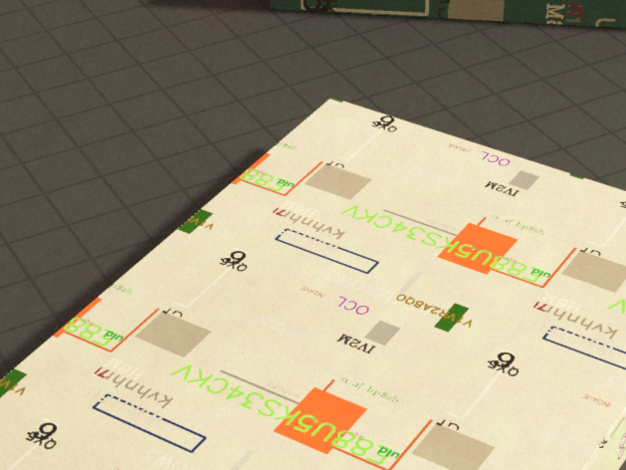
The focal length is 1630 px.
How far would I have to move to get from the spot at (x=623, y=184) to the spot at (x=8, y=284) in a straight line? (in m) 0.19 m
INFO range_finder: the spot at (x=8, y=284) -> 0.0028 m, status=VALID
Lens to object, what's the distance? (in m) 0.0028 m can't be right. It looks like about 0.467 m.
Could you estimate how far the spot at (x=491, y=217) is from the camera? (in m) 0.459 m
